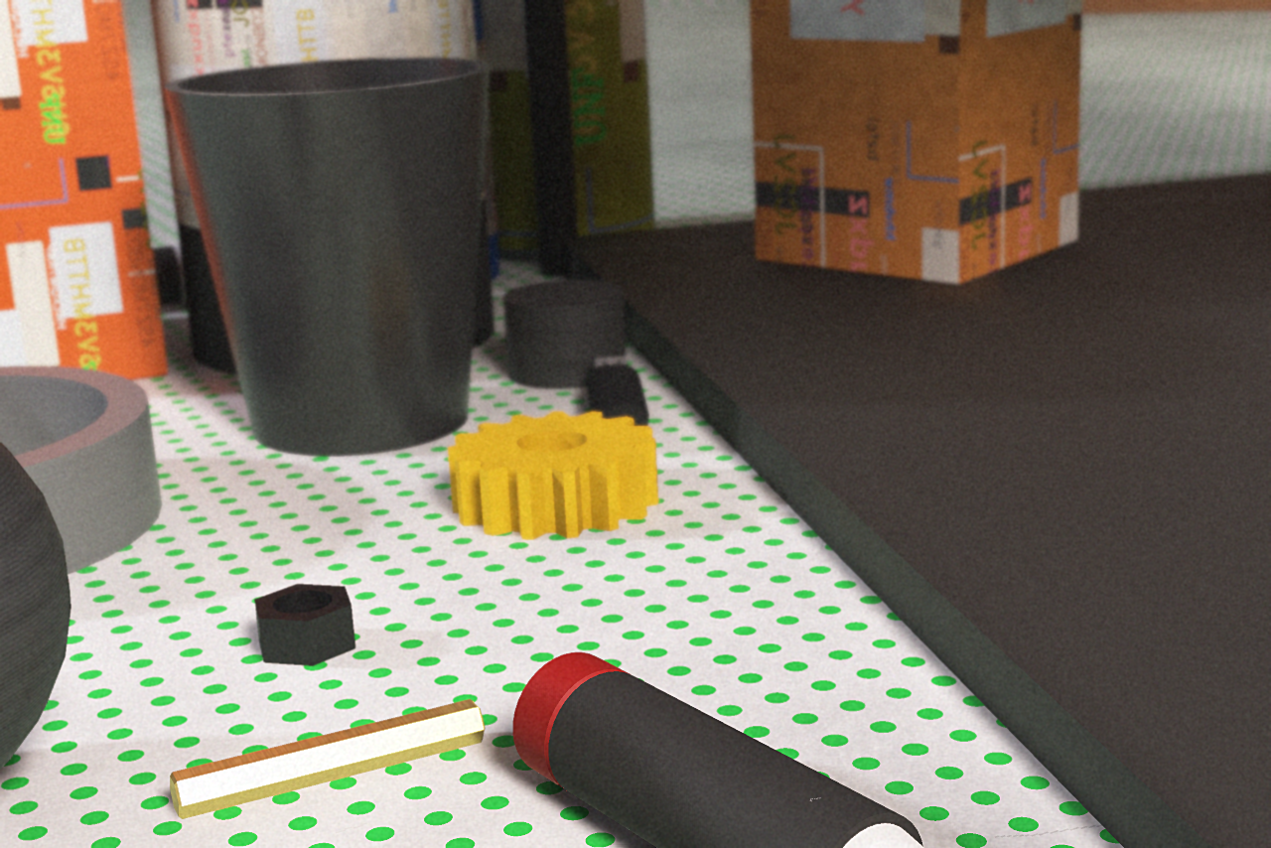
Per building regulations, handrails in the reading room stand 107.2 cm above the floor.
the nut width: 1.6 cm.
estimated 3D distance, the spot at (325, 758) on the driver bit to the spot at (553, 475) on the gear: 10.8 cm.
